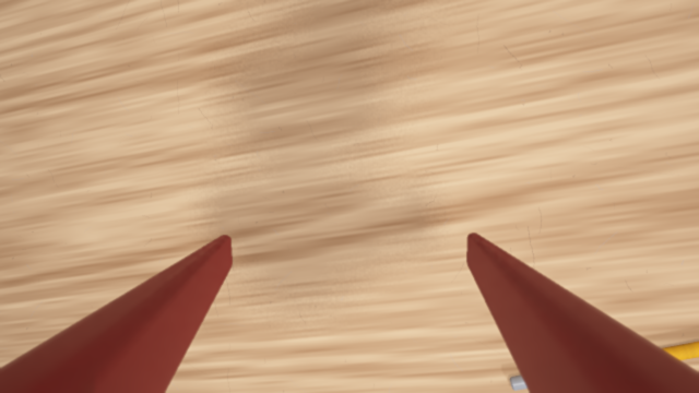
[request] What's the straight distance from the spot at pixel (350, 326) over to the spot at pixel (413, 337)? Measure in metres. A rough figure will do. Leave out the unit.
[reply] 0.04
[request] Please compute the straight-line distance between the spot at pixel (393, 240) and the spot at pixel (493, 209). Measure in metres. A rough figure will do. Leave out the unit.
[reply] 0.06
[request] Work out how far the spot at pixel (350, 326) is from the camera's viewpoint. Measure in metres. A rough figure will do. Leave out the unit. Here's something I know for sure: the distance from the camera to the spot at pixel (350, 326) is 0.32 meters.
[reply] 0.32
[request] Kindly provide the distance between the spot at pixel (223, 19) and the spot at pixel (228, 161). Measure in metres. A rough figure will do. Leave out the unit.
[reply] 0.08
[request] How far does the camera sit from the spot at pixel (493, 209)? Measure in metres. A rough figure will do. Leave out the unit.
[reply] 0.3
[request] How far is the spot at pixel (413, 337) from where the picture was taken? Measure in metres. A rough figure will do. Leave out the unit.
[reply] 0.31
